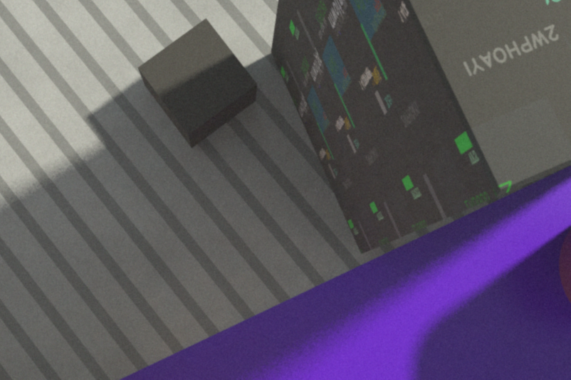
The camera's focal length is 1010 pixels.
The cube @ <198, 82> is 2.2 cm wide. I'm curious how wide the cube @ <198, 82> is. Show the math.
Actual size: about 2.2 cm (your figure)
Answer: 2.2 cm
